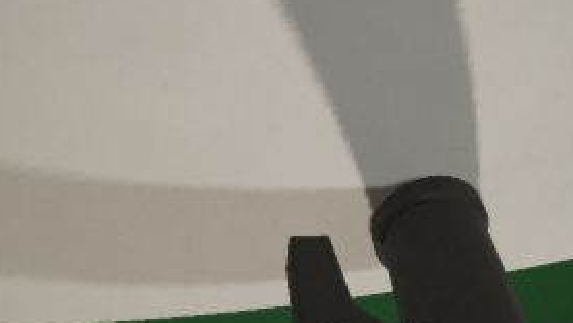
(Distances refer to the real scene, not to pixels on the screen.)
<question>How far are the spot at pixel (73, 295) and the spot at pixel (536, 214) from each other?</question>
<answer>About 387 mm</answer>
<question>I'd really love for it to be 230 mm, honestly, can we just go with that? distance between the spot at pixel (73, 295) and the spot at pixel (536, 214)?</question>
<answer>About 387 mm</answer>
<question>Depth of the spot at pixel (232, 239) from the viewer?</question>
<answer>About 477 mm</answer>
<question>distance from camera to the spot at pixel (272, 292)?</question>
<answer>About 515 mm</answer>
